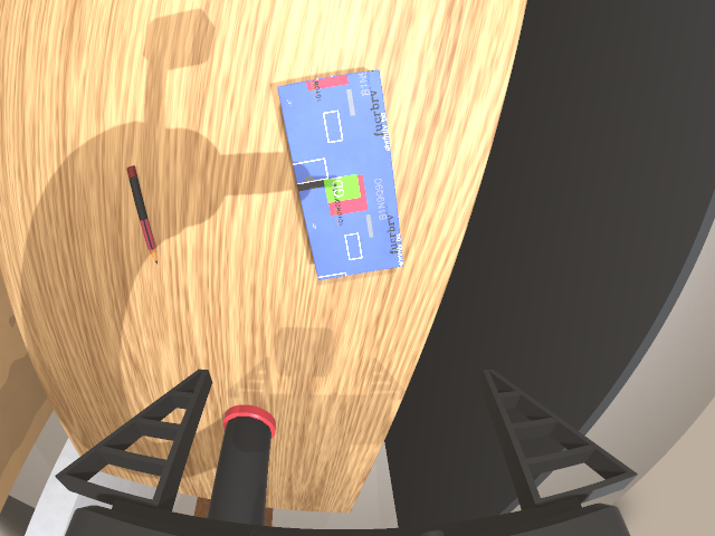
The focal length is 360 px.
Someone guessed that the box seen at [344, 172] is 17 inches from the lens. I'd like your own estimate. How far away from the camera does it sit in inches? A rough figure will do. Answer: About 13 inches
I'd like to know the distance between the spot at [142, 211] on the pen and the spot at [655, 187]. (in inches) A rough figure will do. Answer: About 22 inches
